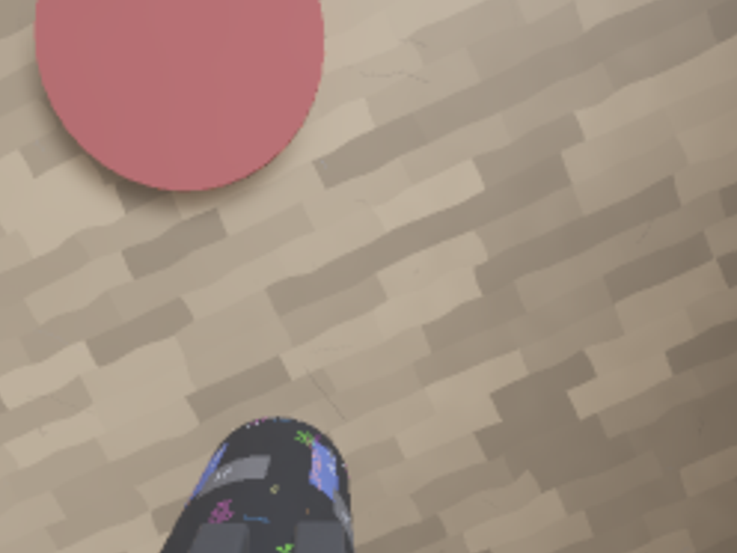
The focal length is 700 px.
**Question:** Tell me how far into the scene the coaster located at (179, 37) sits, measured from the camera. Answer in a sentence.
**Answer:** The camera is 24.2 cm from the coaster located at (179, 37).

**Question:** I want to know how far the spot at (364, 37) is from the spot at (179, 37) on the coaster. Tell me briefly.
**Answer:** About 6.2 cm.

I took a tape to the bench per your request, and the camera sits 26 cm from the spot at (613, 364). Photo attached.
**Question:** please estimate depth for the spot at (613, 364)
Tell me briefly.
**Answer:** According to the information above, 26 cm.

